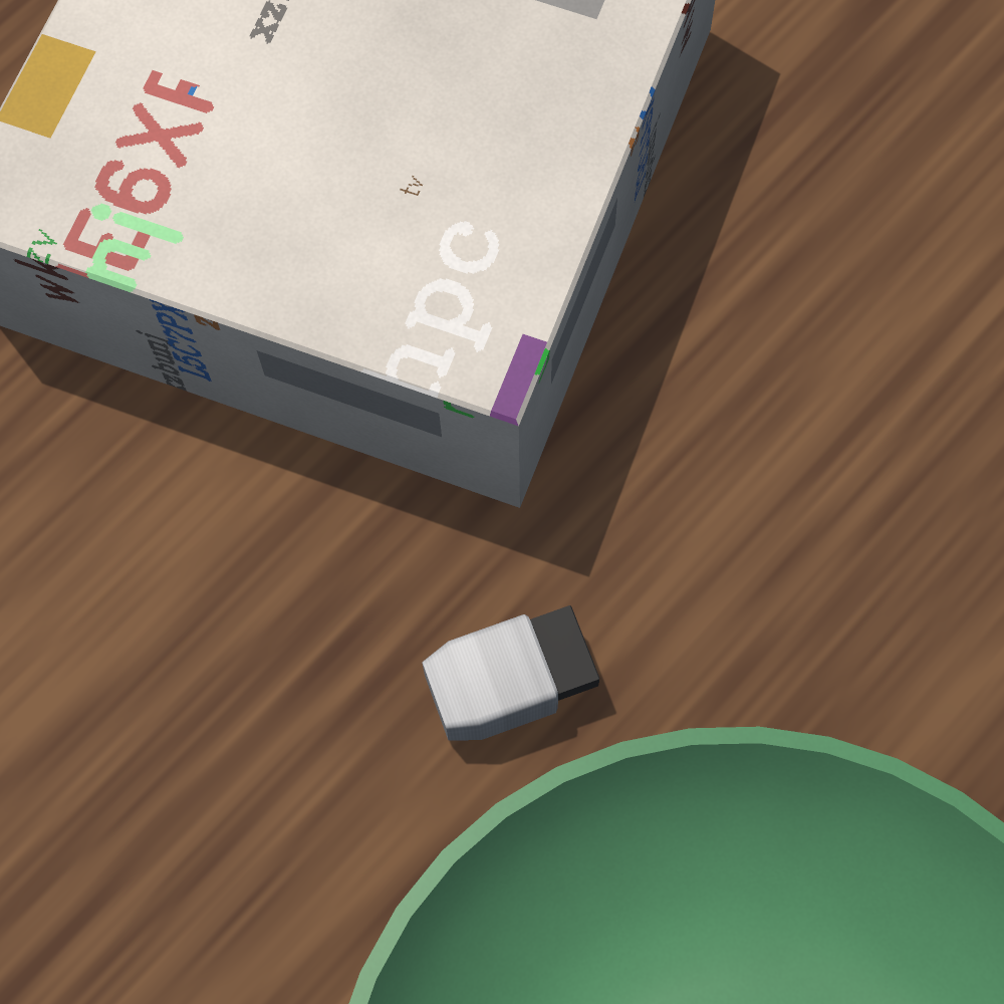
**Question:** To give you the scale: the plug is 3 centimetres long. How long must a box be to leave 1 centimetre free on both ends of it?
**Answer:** That would be 5 centimetres.

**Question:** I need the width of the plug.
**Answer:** 1.9 centimetres wide.

